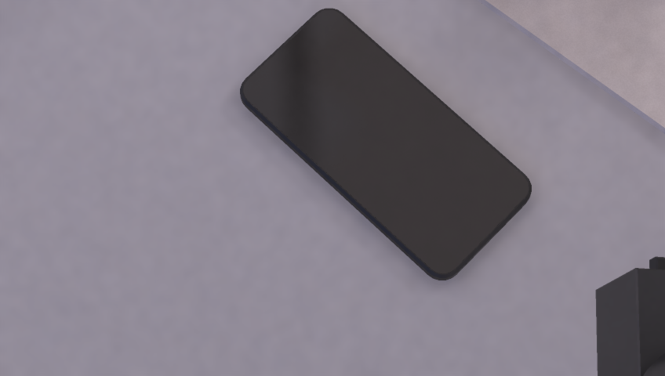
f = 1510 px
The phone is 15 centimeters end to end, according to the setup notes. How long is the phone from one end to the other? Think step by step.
Real size ≈ 15.0 cm (as stated)
So the length is 15.0 cm.
